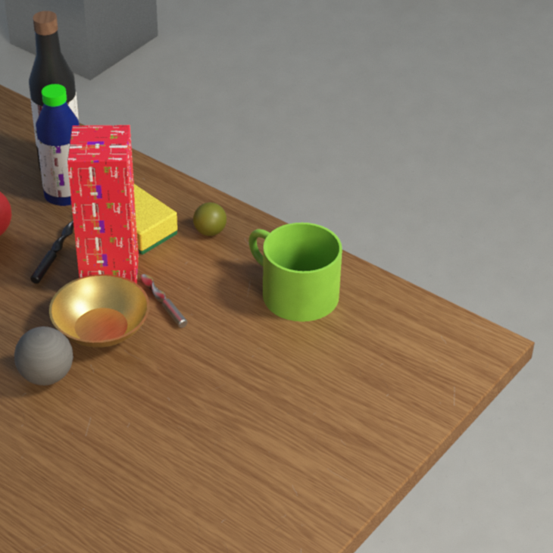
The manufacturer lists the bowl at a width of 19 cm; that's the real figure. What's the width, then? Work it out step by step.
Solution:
Actual size ≈ 19.0 cm (from the question)
There's nothing to calculate: the width is 19.0 cm.
